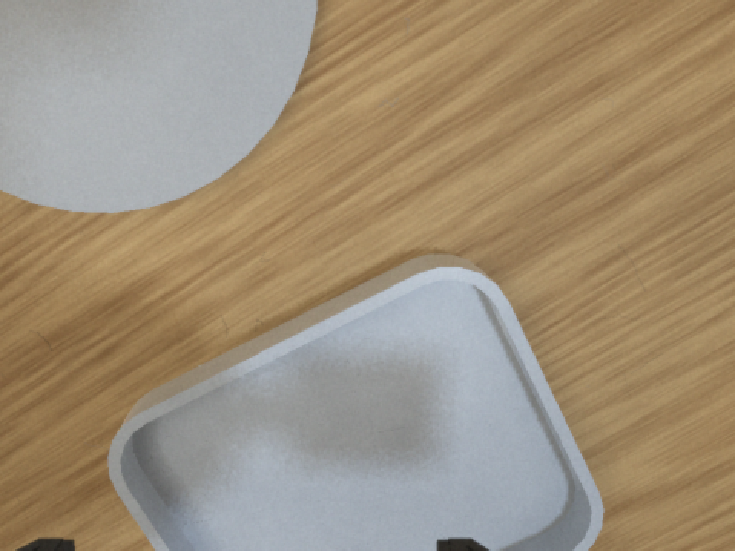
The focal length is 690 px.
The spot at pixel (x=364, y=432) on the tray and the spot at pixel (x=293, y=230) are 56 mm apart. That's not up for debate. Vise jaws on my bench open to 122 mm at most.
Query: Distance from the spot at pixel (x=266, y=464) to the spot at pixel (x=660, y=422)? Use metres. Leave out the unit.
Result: 0.106
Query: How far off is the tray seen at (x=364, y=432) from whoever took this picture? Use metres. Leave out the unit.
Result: 0.18
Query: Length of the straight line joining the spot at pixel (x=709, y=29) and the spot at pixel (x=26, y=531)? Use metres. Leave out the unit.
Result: 0.216
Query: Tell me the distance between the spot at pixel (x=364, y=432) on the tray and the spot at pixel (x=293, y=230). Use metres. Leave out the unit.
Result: 0.056
